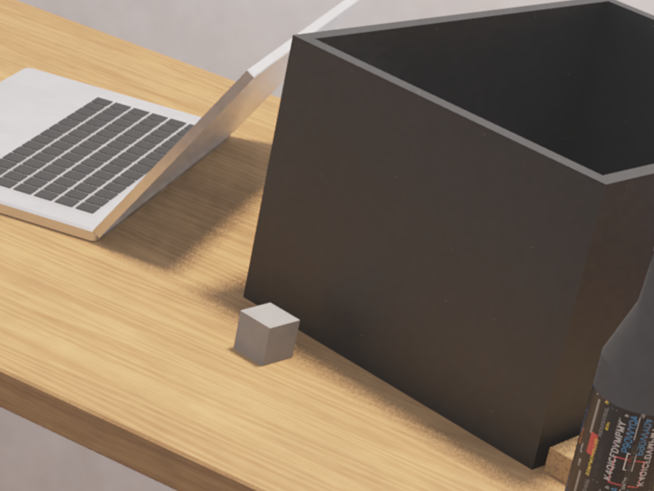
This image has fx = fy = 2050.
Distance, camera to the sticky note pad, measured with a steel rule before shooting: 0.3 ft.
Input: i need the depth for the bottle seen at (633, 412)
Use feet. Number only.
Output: 4.3
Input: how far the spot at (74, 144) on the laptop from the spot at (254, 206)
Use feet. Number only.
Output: 0.6
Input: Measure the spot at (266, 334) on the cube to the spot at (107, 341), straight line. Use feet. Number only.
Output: 0.4
